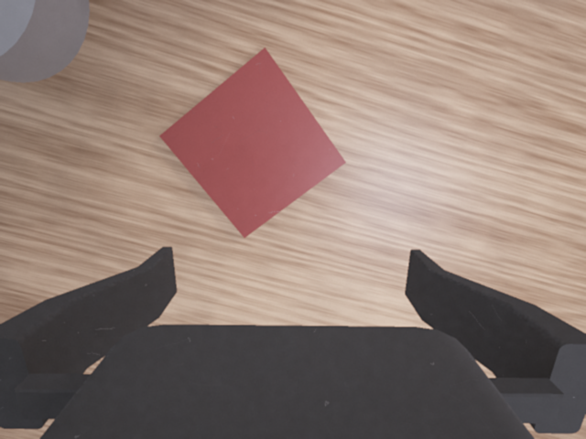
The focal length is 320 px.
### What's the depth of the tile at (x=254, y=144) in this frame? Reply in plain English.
Its depth is about 9.6 in.

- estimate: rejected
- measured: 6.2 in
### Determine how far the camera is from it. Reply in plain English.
It's 6.2 in.

